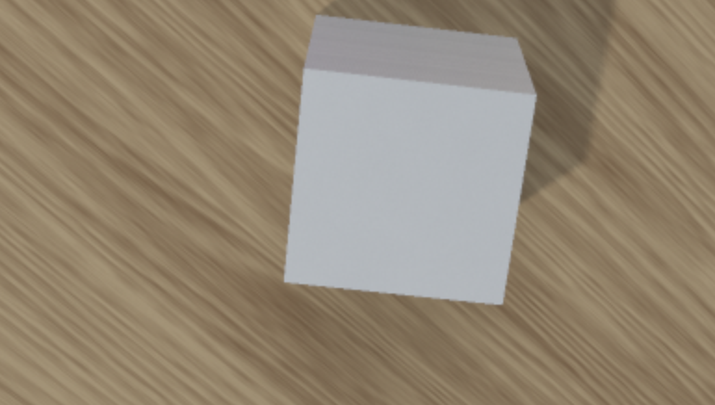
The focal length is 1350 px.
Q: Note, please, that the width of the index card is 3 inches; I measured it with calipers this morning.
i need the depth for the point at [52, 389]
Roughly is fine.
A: 12 inches
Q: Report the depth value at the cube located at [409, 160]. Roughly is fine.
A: 9 inches
